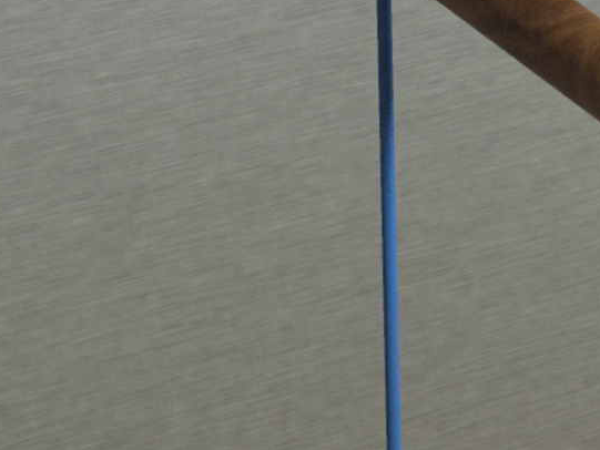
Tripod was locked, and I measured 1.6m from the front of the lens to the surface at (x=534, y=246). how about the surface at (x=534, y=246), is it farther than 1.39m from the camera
Yes.

